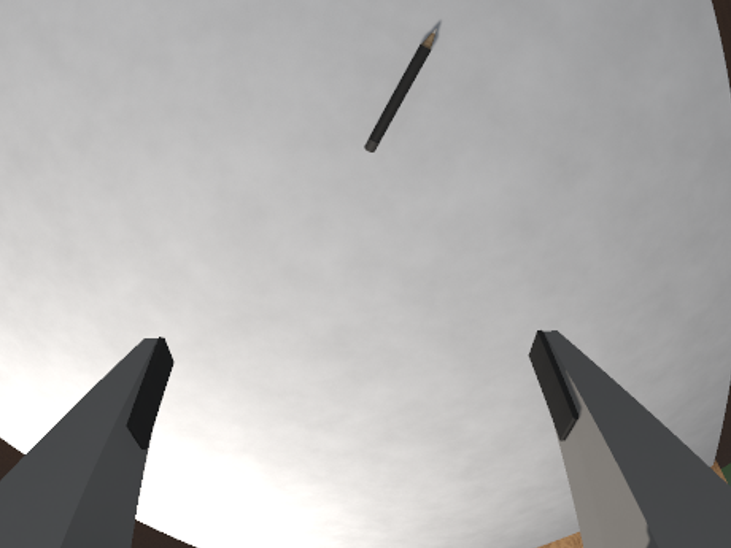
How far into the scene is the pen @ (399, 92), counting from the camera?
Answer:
0.274 metres
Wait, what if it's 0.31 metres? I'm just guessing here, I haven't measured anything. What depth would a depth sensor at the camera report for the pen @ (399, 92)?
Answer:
0.274 metres
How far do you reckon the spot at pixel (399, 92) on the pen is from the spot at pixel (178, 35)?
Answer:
0.15 metres
